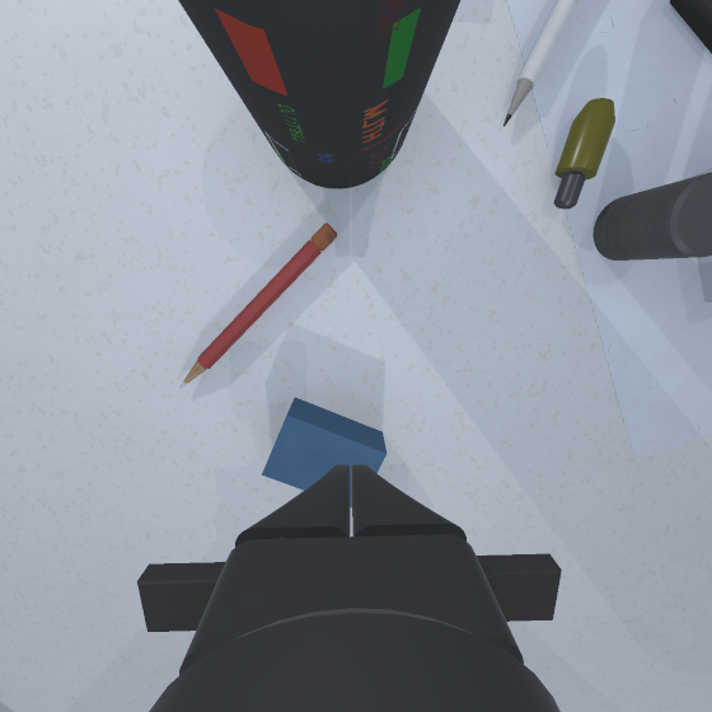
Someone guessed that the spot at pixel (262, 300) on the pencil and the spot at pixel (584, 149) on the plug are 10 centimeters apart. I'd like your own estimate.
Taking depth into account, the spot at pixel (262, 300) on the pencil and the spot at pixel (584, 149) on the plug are 16 centimeters apart.
